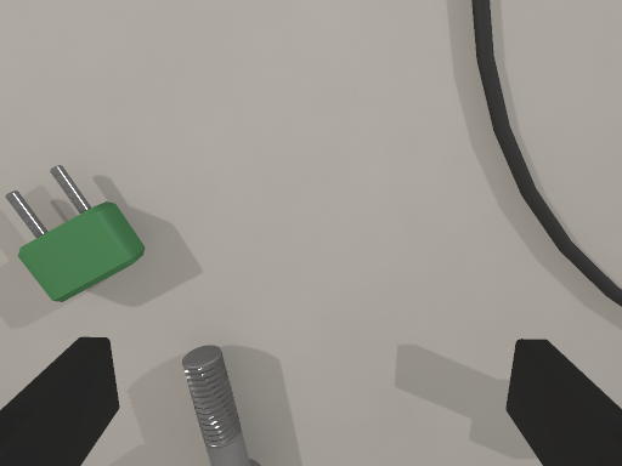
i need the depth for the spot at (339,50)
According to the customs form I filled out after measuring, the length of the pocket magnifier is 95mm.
about 144mm
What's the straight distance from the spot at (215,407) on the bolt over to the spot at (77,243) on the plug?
about 80mm
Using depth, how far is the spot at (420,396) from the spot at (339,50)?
about 149mm
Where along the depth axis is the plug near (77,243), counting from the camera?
about 141mm
